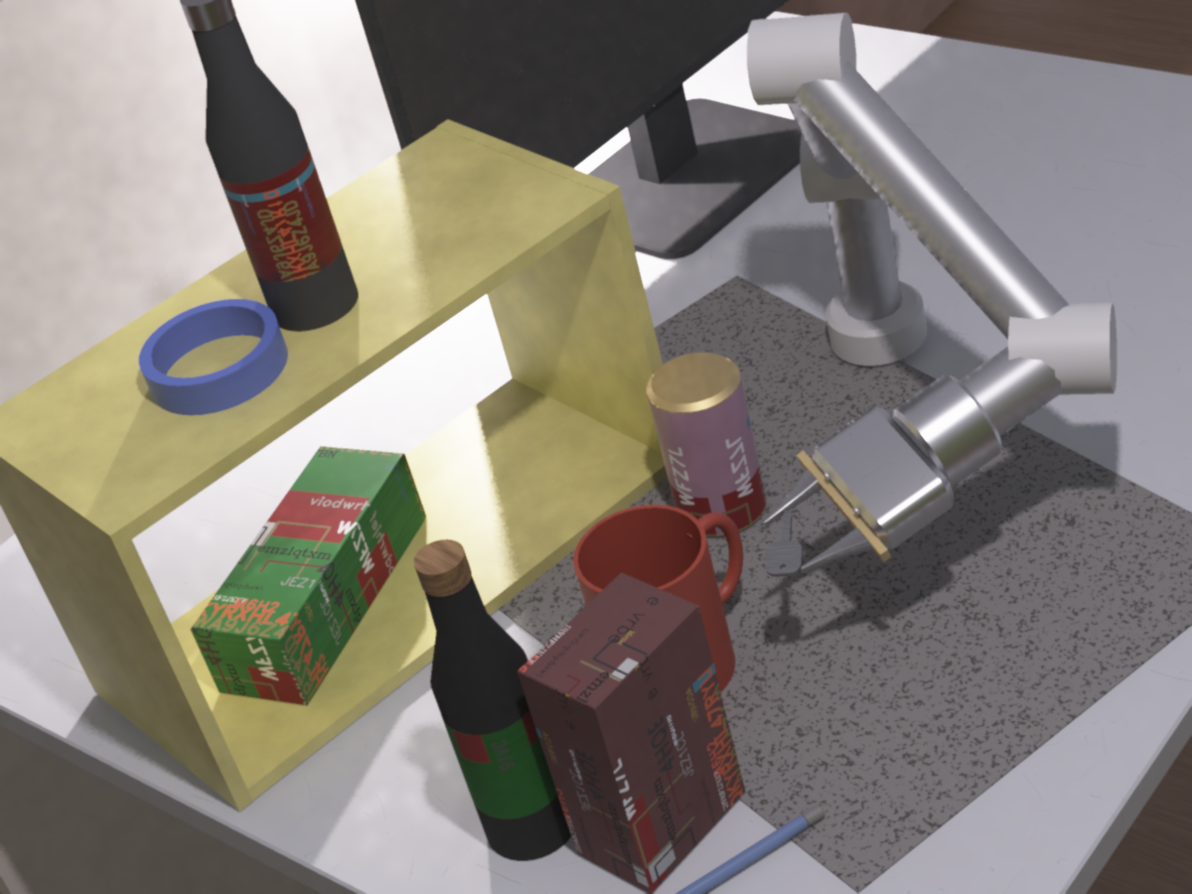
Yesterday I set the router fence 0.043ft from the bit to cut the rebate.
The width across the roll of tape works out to 0.3ft.
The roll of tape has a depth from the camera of 4.4ft.
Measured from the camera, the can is 4.8ft away.
